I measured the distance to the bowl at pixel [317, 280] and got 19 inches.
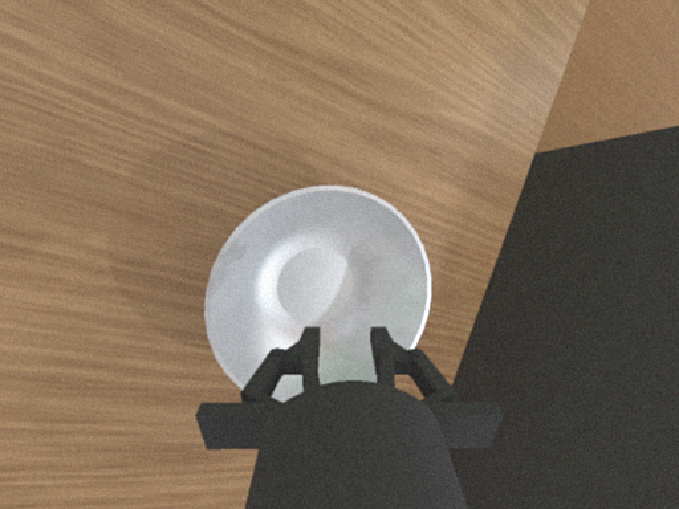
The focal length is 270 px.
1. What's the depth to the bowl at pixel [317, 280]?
19 inches
